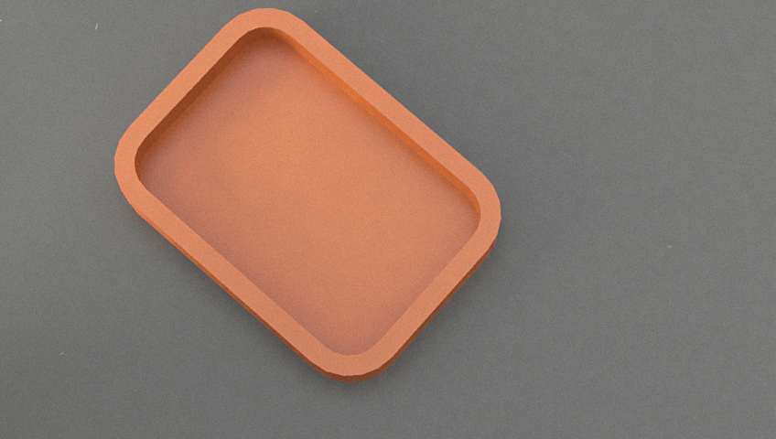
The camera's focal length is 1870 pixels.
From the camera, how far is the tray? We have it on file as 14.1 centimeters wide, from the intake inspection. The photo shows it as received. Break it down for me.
Real span = 14.1 cm (your figure)
Opposite edges: (177, 76), (440, 308)
Span in pixels = sqrt((440 - 177)**2 + (308 - 76)**2) = 351 px
Depth = focal length * real span / span in pixels = 1870 * 14.1 / 351 = 75.1 cm
